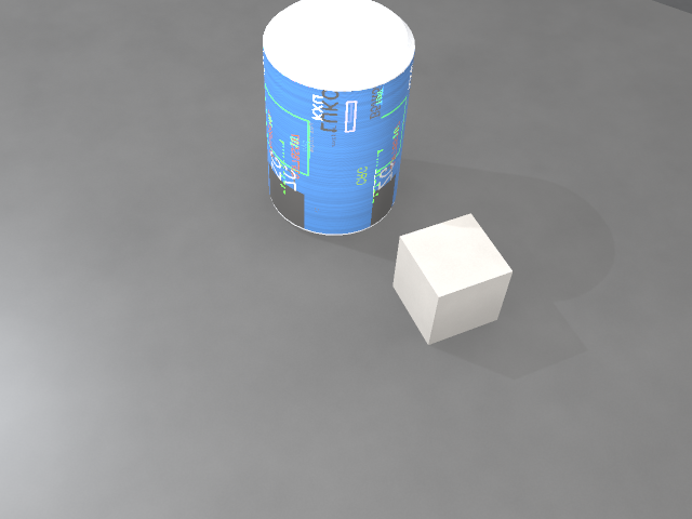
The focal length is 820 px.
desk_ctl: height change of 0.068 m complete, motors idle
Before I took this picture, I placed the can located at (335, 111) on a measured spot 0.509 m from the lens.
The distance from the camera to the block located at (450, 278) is 0.517 m.
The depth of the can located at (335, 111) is 0.509 m.
